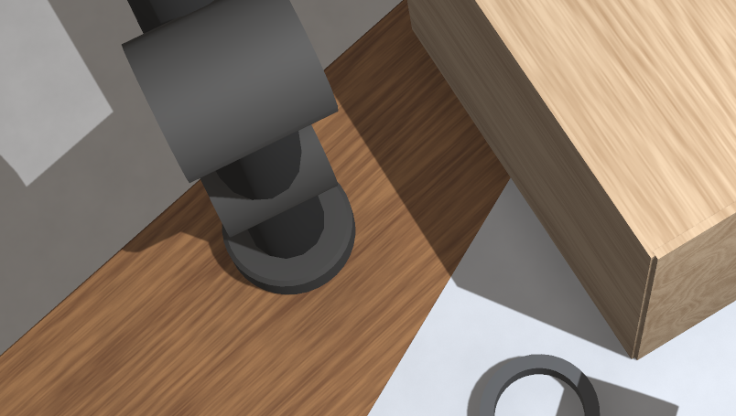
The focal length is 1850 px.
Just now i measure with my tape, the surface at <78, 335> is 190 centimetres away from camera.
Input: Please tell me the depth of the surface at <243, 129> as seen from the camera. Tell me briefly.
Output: 120 centimetres.
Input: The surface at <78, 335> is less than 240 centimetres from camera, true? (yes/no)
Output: yes
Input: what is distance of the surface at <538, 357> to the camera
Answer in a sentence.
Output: The depth is 182 centimetres.
